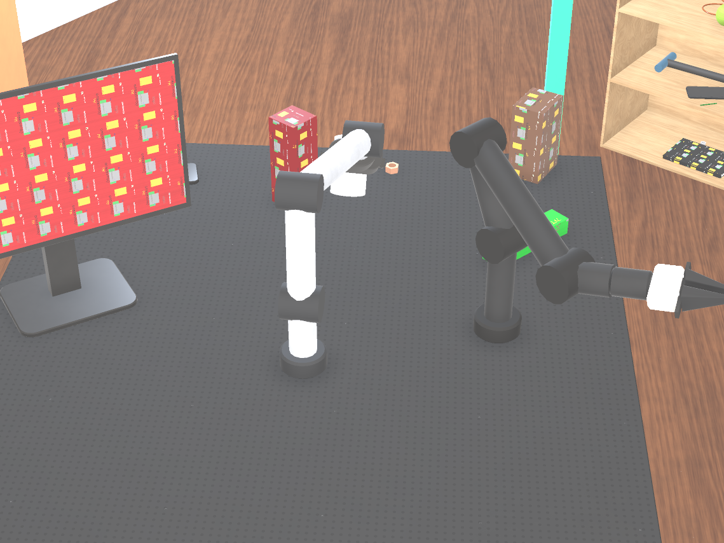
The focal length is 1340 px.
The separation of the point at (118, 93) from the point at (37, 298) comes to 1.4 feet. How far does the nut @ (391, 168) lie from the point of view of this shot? 9.3 feet
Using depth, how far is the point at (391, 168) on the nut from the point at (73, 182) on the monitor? 2.5 feet
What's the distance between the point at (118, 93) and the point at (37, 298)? 1.4 feet
